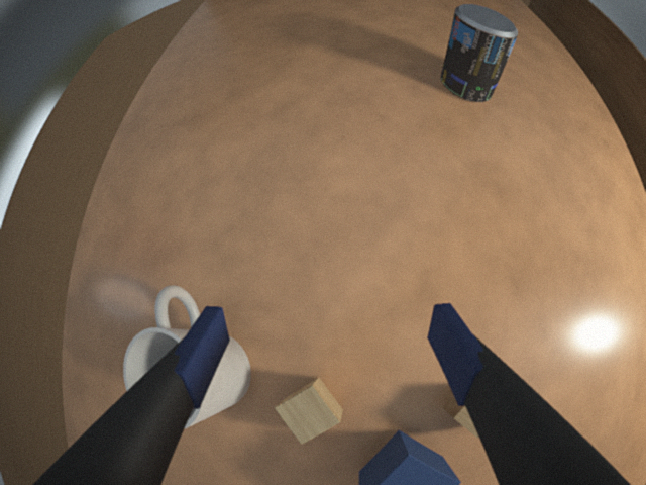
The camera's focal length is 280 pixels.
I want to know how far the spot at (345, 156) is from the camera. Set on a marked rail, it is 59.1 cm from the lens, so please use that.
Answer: 59.1 cm.
